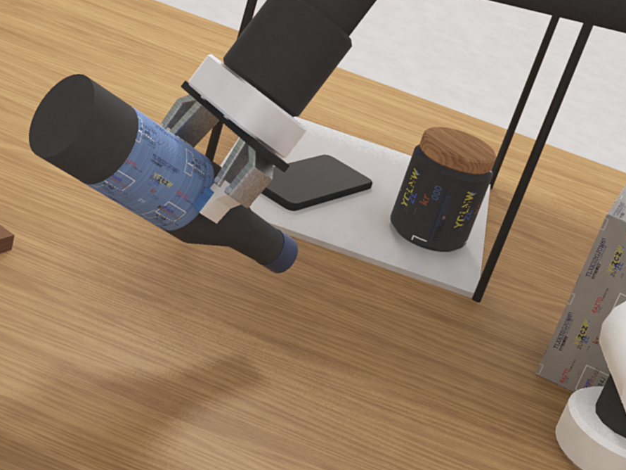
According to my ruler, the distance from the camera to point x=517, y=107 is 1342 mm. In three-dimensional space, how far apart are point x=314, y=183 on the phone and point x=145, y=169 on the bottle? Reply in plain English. Straight line: 440 mm.
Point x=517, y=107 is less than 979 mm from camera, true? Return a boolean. False
